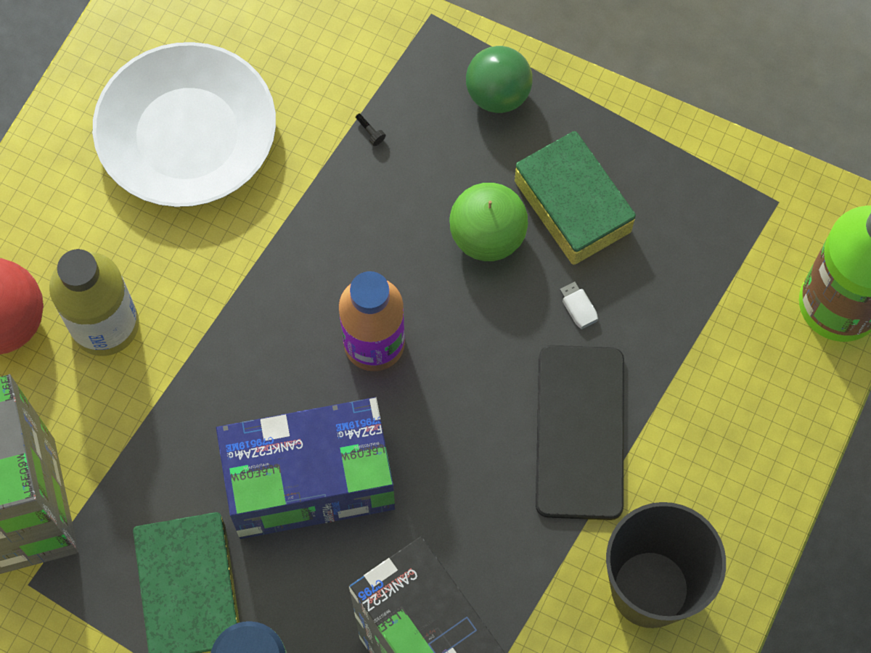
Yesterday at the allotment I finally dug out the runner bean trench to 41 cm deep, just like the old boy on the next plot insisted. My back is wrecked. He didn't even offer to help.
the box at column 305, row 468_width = 12 cm
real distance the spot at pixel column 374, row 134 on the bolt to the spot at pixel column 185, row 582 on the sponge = 41 cm
